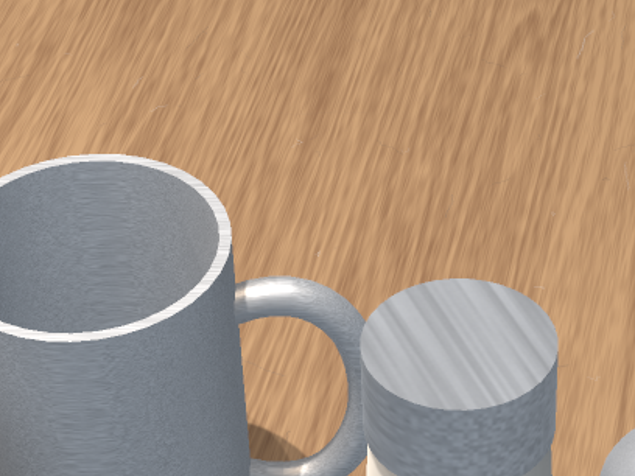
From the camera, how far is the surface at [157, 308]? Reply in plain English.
It's about 62.3 cm away.

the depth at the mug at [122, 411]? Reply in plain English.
55.7 cm, roughly.

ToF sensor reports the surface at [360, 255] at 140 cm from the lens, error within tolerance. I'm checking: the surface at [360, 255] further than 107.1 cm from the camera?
Yes.

